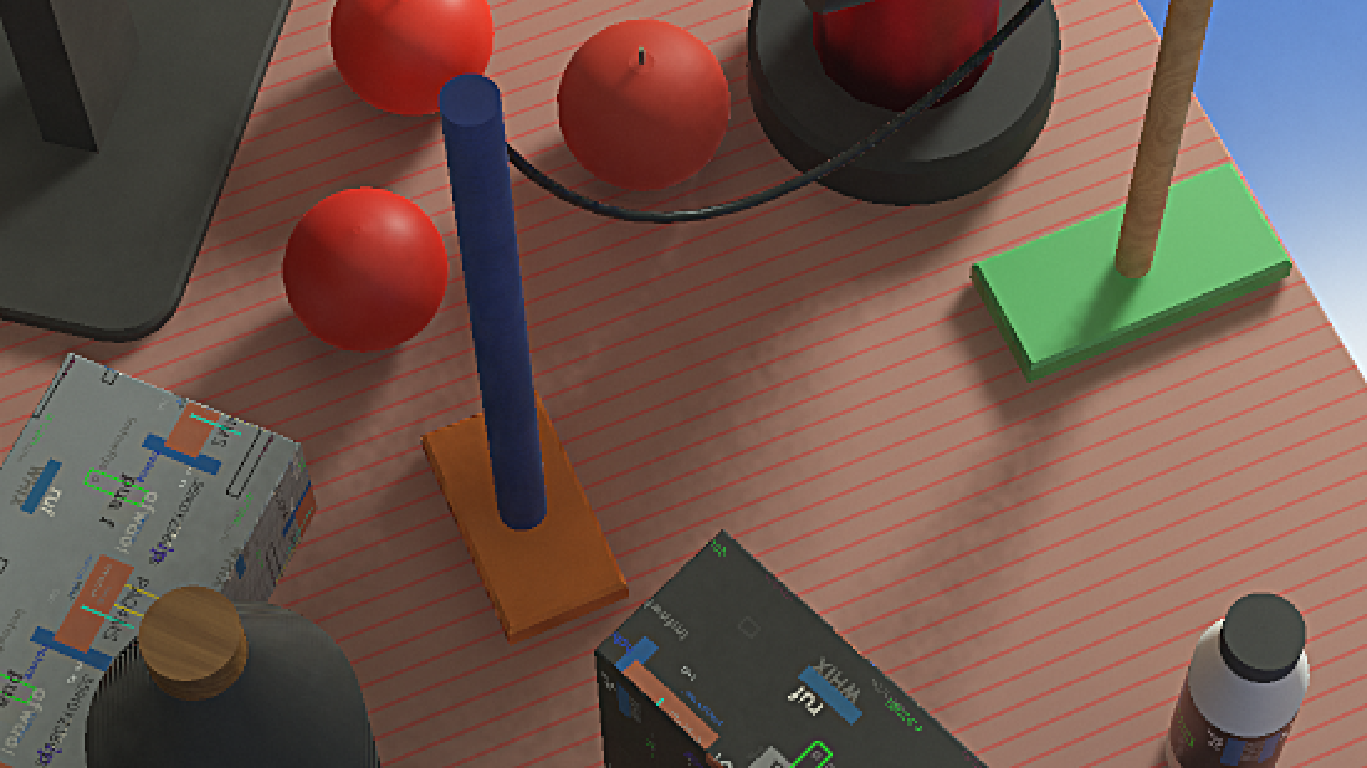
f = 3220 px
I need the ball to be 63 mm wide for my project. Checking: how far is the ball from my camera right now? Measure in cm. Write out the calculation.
Physical span ~ 6.5 cm
Edge pixels: (284, 270), (446, 270)
Span in pixels = 446 - 284 = 162 px
Distance = focal length * physical span / span in pixels = 3220 * 6.5 / 162 = 129.2 cm
